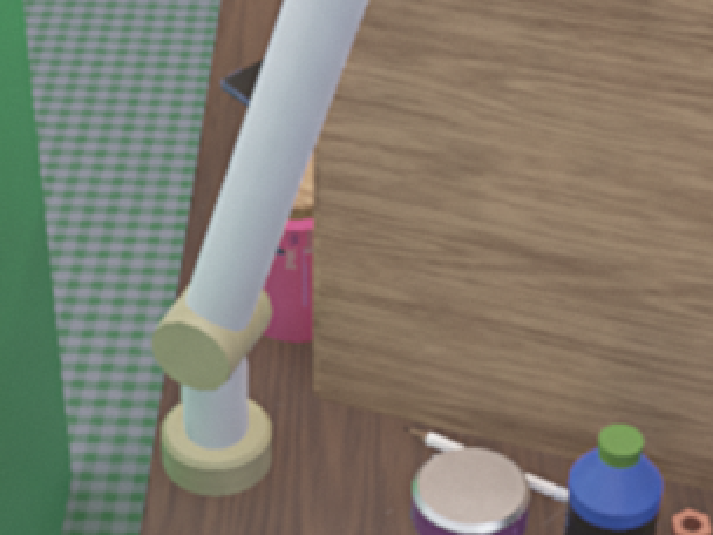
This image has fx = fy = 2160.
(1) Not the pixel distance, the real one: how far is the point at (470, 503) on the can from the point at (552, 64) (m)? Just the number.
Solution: 0.33
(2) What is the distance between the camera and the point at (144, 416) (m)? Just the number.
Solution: 2.85
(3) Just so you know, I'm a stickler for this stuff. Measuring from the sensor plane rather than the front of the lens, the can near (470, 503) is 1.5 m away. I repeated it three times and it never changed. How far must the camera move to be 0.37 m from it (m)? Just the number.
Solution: 1.13
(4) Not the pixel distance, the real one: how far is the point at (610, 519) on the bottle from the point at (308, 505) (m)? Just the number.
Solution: 0.24
